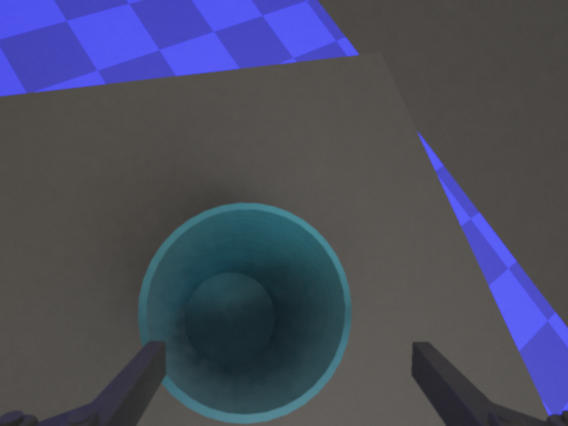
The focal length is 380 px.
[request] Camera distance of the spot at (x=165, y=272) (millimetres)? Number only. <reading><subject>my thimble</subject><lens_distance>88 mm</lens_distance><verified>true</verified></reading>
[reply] 165
